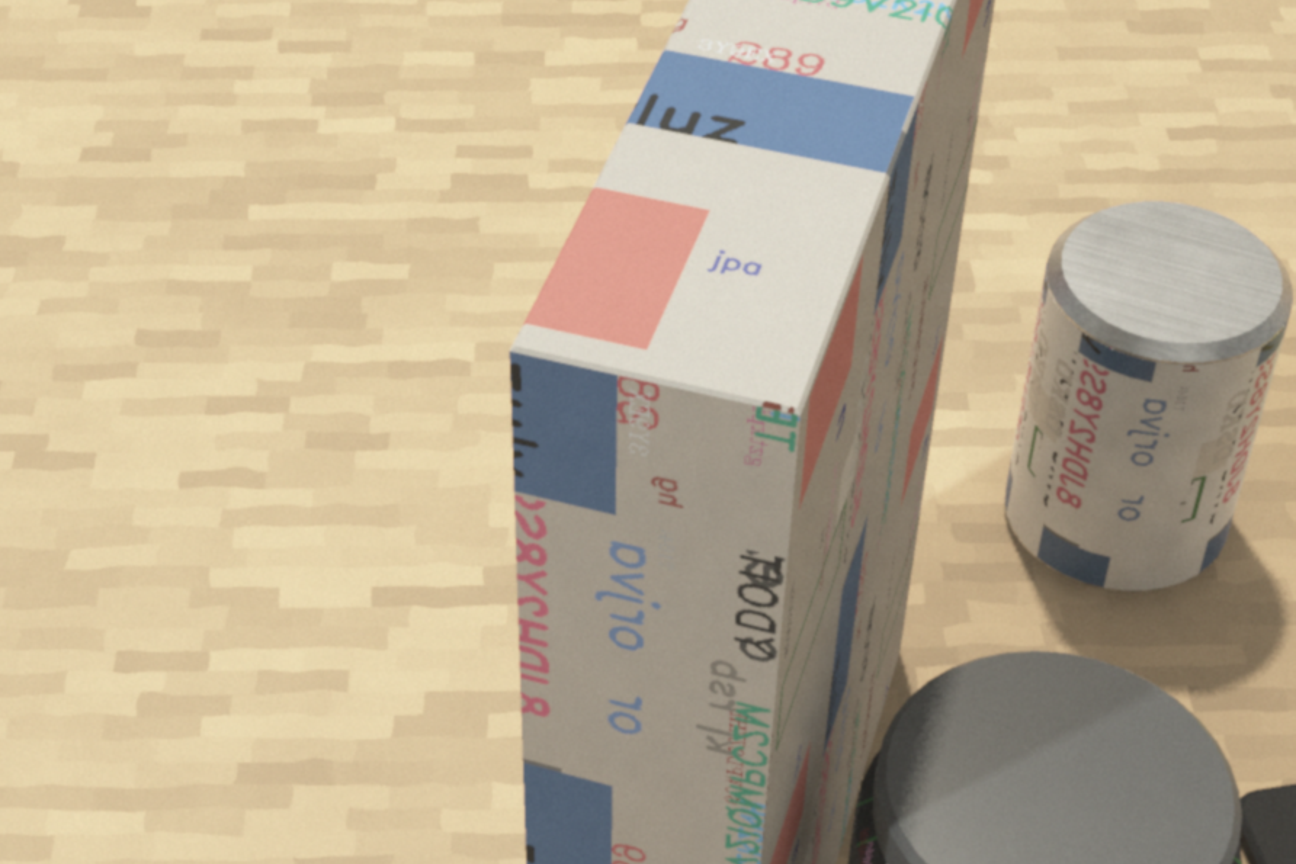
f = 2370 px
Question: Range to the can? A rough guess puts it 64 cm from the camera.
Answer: 70.7 cm

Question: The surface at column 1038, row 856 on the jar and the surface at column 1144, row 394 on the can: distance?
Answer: 22.7 cm

